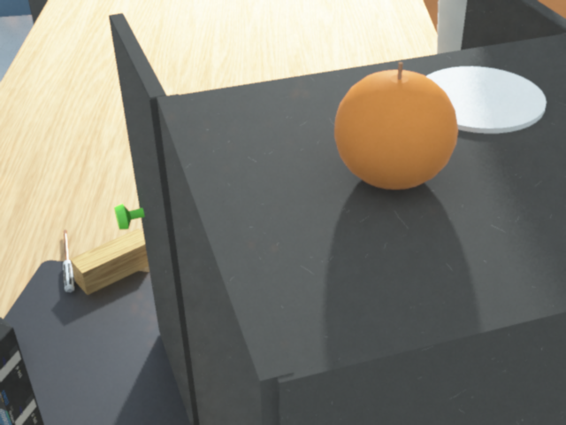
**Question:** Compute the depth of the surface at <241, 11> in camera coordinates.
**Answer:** Depth: 177.2 centimeters.

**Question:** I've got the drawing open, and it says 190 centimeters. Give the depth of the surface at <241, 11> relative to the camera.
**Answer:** You said it's 190 centimeters.

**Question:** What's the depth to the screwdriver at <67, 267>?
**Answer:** The depth is 112.3 centimeters.

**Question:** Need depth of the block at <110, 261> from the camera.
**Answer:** The camera is 109.4 centimeters from the block at <110, 261>.

